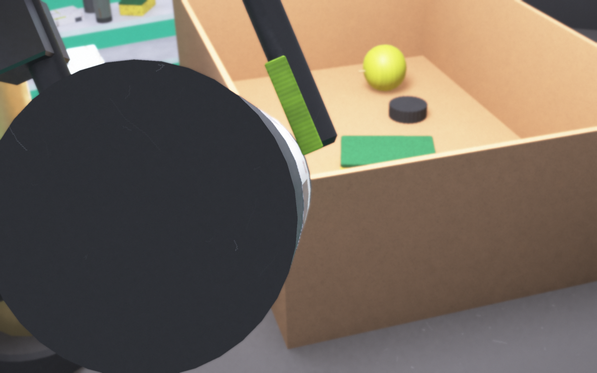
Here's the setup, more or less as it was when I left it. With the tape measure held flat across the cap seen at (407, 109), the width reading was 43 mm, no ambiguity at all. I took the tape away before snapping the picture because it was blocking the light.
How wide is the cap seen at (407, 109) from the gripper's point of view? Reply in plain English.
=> You said it's 43 mm.
